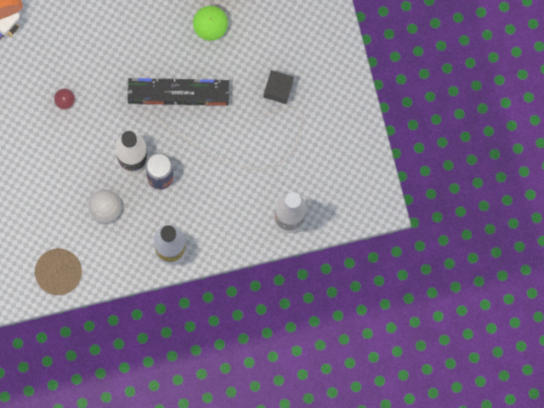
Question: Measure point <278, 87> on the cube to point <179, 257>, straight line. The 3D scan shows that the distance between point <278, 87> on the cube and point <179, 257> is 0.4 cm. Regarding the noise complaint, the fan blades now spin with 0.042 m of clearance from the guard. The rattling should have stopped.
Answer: 0.4 cm can't be right. It looks like about 0.4 m.

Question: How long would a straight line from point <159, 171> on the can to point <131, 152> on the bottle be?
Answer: 0.07 m

